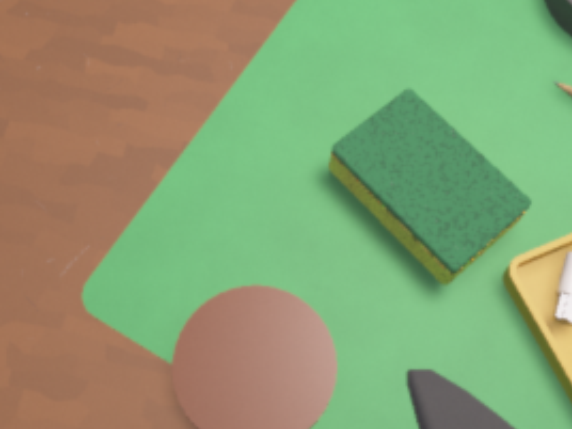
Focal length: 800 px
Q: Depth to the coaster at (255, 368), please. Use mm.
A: Approximately 441 mm
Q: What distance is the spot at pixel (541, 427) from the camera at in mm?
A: Approximately 438 mm
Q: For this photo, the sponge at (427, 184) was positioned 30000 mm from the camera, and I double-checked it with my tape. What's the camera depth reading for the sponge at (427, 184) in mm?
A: About 464 mm, going by the photo. Is 30000 mm a typo?
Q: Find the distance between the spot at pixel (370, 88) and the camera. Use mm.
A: Approximately 521 mm
